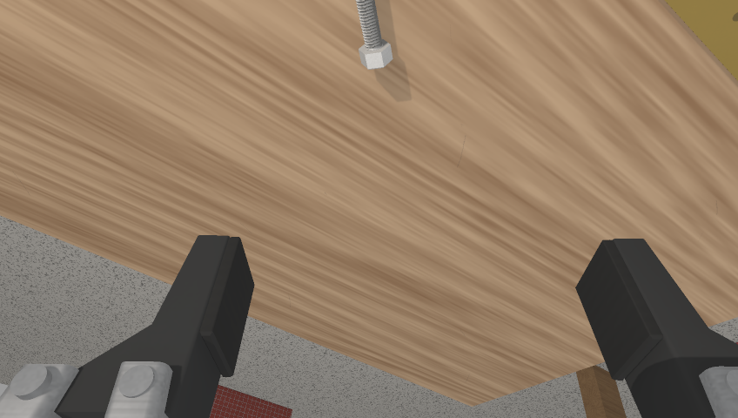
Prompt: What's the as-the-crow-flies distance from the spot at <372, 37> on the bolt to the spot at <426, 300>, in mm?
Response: 217 millimetres.

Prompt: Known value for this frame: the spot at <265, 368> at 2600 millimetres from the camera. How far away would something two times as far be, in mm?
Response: 5200 millimetres.

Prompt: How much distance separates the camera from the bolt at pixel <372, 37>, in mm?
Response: 183 millimetres.

